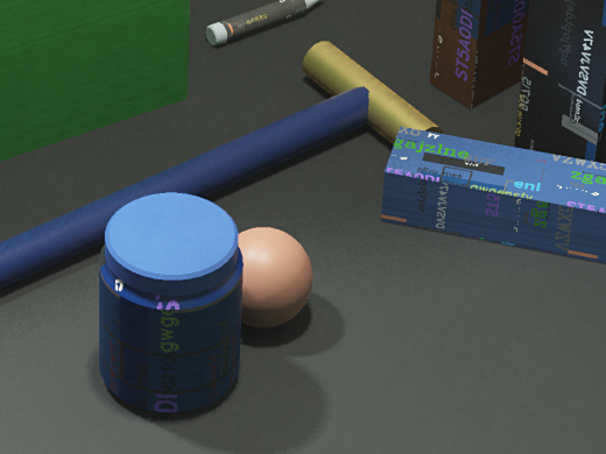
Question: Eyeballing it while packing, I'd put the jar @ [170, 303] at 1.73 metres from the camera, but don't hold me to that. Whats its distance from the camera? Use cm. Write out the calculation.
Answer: Actual size: about 11.8 cm
Edges: (171, 193), (171, 411)
Size in the image = 411 - 193 = 218 px
Focal length: about 2620 px
Distance from the camera = focal length * actual size / size in the image = 2620 * 11.8 / 218 = 141.8 cm
